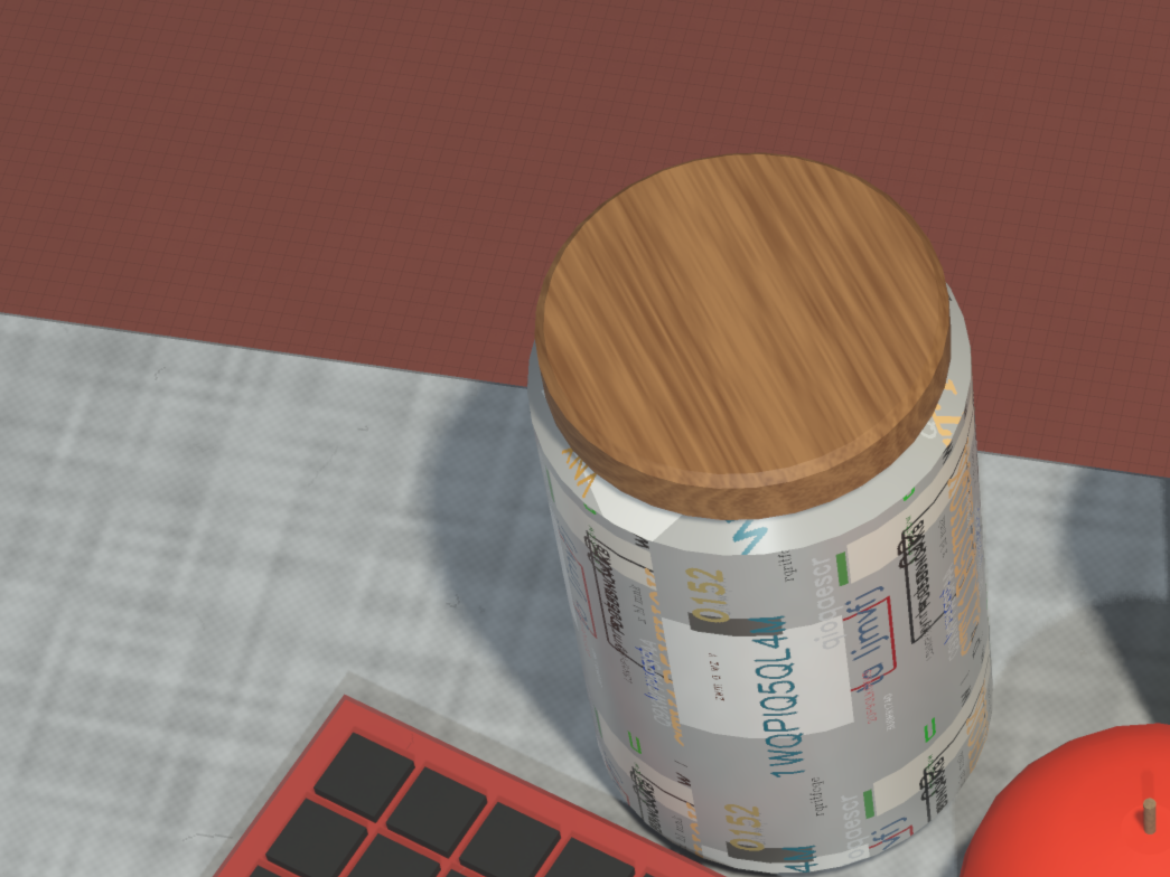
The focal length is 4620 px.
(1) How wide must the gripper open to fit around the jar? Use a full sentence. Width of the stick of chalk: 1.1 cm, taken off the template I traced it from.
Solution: The width of the jar is 8.7 cm.
